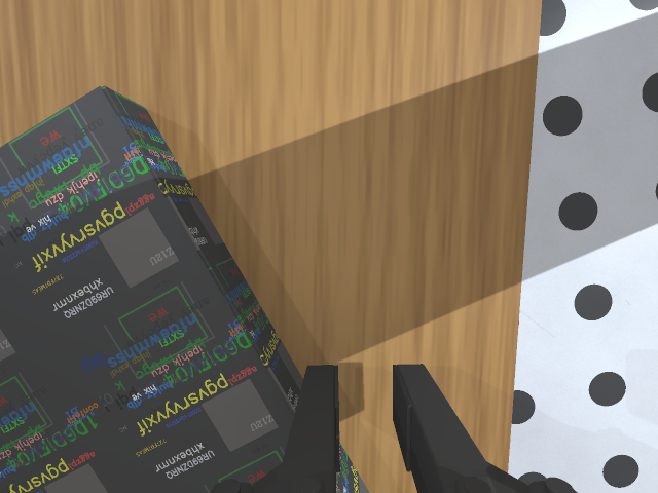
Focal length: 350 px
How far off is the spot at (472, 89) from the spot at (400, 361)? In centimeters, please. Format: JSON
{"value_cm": 10.9}
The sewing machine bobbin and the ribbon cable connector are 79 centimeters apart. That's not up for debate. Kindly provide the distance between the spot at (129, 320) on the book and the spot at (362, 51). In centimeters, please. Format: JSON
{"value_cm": 12.6}
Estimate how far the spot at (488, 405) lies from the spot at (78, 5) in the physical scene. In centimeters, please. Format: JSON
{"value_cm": 22.3}
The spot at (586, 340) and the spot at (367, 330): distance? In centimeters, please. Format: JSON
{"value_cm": 8.8}
